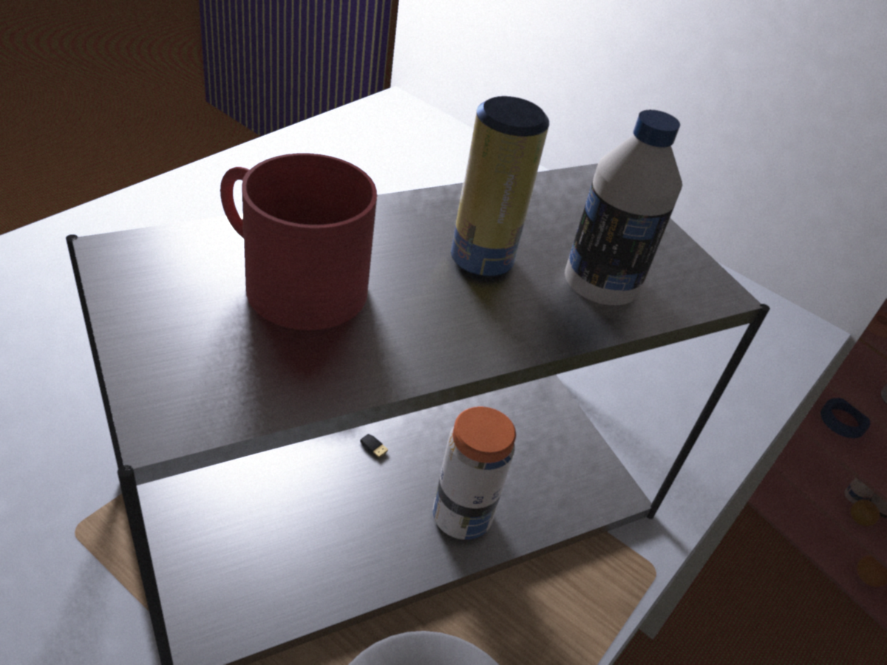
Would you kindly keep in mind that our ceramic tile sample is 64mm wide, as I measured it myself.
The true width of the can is 51mm.
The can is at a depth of 574mm.
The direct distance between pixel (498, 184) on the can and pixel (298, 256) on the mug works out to 156mm.
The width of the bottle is 62mm.
